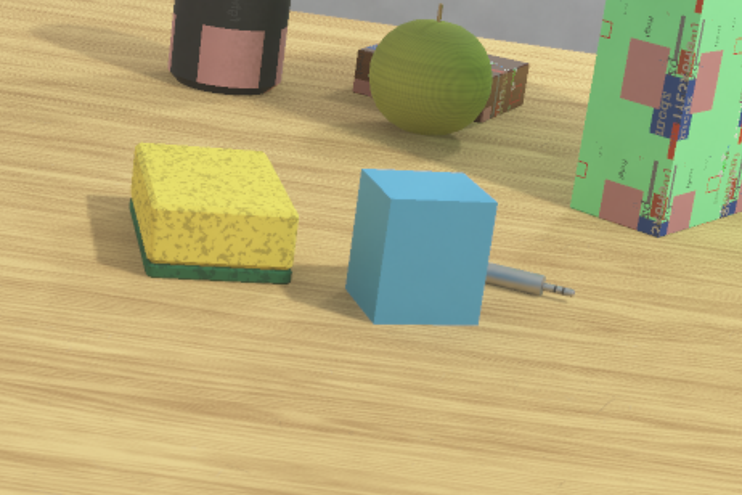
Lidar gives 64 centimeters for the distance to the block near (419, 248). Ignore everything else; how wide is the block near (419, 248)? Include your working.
Depth ≈ 64.0 cm (as stated)
Endpoints: (351, 239), (488, 258)
Span in the image = √((488 - 351)² + (258 - 239)²) = 138 px
Focal length ≈ 1710 px
Real span = depth × span in the image / focal length = 64.0 × 138 / 1710 = 5.2 cm
